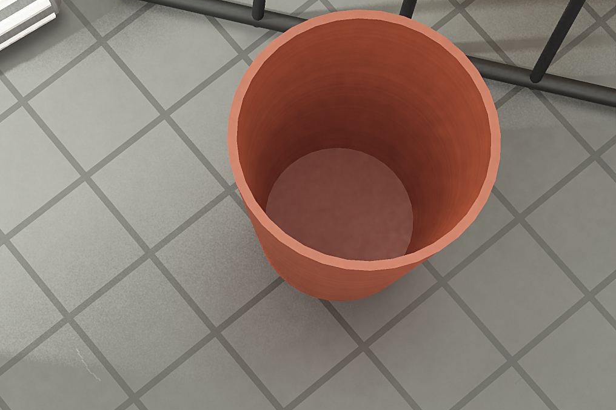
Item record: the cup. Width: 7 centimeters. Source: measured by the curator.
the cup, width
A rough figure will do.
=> 7 centimeters.
